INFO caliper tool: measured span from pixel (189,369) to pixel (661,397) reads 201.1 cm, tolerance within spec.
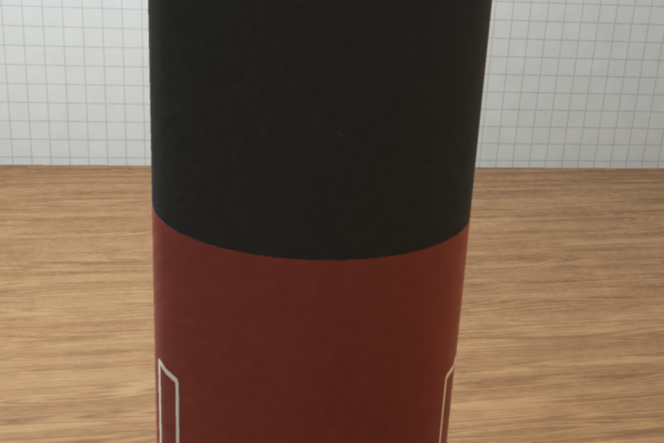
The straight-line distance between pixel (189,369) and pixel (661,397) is 201.1 cm.
